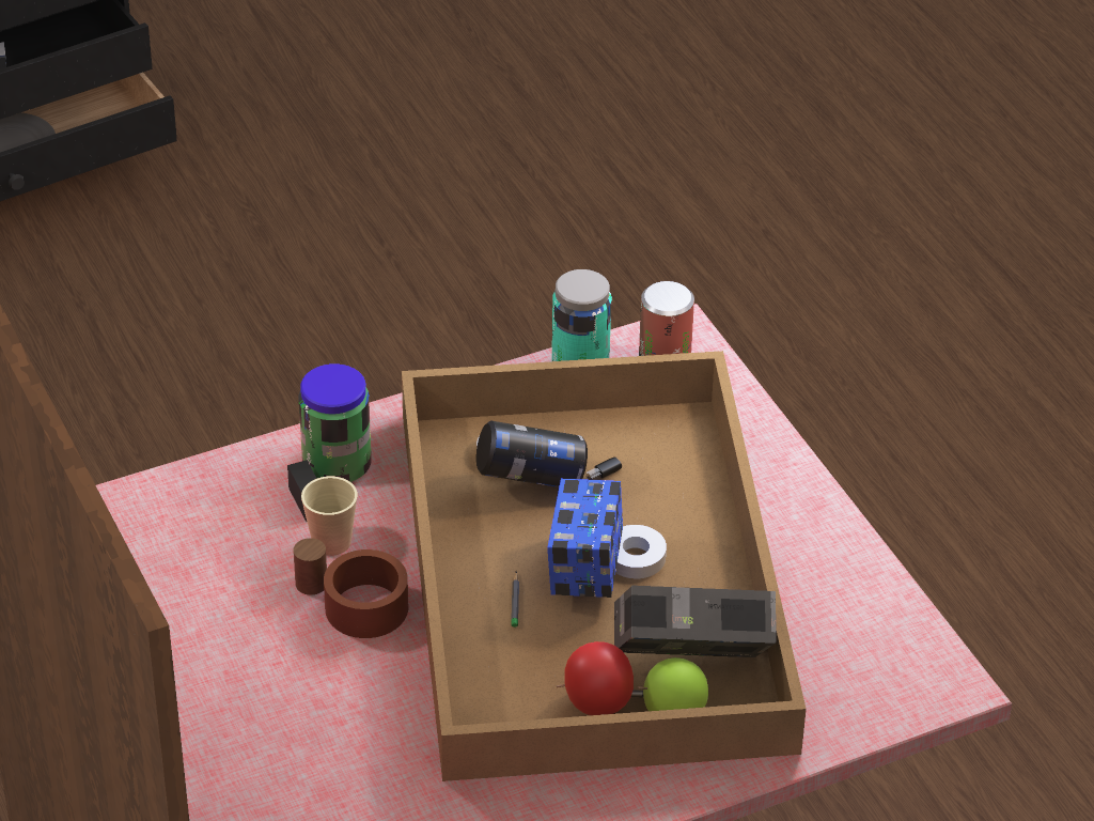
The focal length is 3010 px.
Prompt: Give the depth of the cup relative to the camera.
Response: 3.59 m, roughly.

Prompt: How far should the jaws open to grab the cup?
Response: Somewhere near 0.06 m.

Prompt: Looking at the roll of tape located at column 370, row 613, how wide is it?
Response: Maybe 0.1 m.

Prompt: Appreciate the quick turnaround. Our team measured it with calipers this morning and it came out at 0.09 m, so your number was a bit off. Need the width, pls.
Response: 0.09 m wide.

